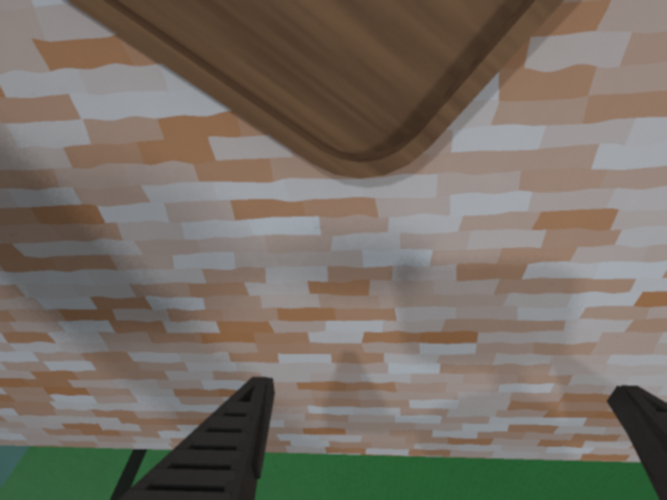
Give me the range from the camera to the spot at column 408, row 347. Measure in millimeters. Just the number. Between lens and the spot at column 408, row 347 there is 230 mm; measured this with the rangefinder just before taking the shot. 230
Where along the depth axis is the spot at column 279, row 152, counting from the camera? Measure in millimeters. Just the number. 160
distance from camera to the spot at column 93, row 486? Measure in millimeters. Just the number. 2214
